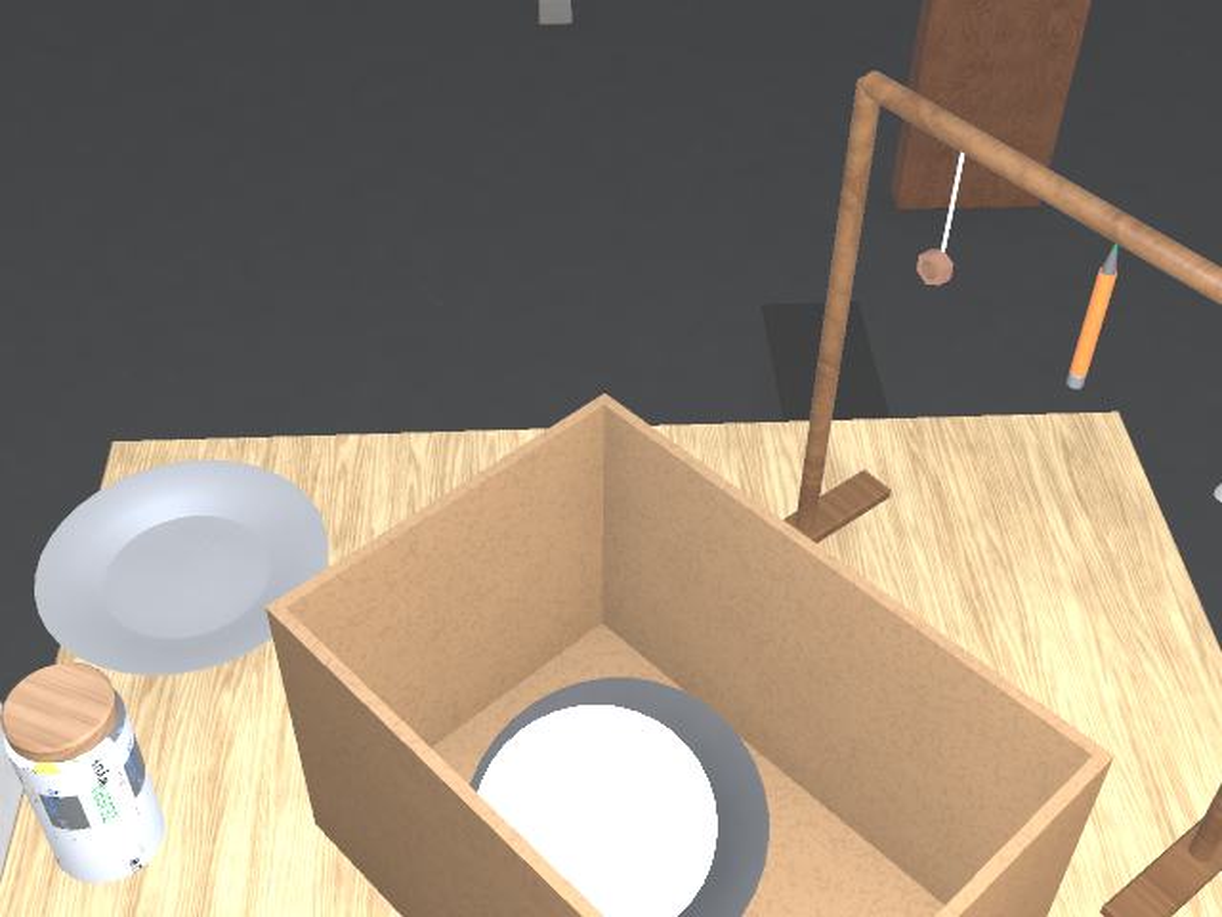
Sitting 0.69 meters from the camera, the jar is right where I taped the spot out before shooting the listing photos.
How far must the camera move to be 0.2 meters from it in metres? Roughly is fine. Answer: 0.49 meters
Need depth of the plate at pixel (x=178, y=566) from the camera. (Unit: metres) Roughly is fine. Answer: 0.9 meters
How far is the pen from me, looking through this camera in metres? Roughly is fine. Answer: 0.66 meters
